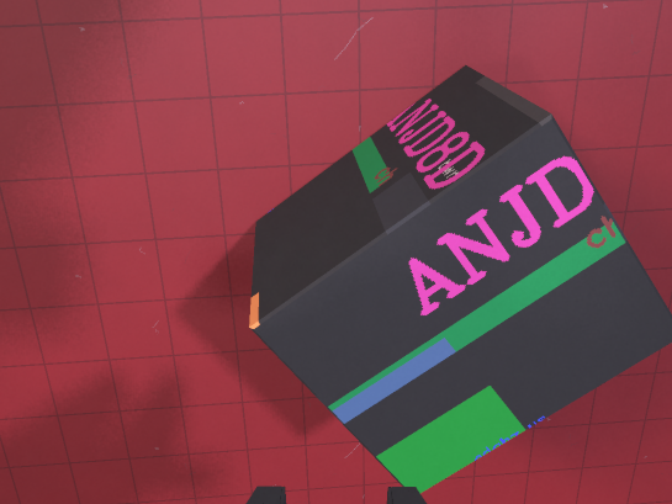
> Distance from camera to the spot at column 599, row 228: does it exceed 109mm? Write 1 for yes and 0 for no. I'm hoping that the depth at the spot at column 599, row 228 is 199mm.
1
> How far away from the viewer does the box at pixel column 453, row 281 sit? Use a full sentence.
The box at pixel column 453, row 281 has a depth from the camera of 168mm.
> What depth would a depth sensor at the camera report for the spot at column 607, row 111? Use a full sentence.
Seen from the camera, the spot at column 607, row 111 lies at a depth of 231mm.
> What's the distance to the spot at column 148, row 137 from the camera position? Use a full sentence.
The range from the camera to the spot at column 148, row 137 is 221mm.
